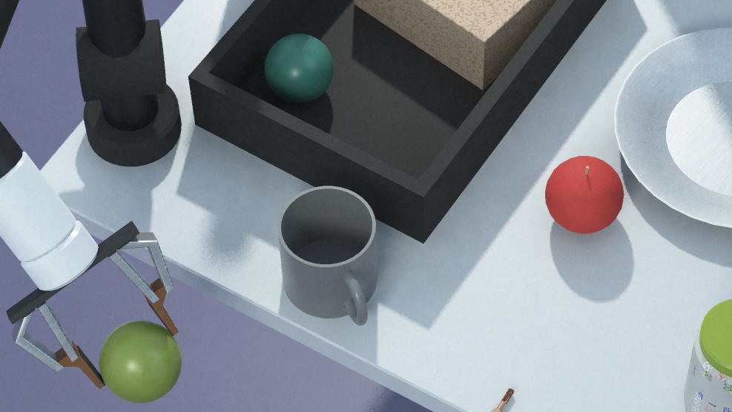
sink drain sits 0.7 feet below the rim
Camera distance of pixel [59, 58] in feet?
9.8 feet

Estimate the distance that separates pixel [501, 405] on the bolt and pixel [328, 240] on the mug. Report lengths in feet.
0.8 feet

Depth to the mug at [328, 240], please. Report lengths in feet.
6.3 feet

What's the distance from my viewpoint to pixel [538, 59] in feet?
6.5 feet

